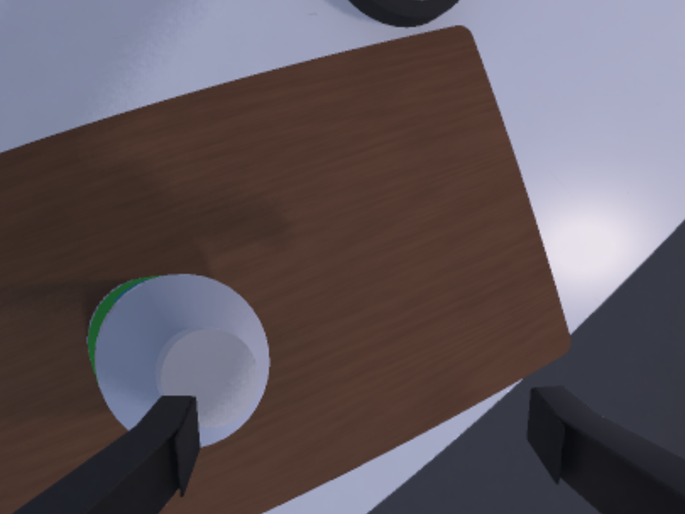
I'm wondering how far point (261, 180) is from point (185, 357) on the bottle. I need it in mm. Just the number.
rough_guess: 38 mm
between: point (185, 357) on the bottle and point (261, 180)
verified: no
179

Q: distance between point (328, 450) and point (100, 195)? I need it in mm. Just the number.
183

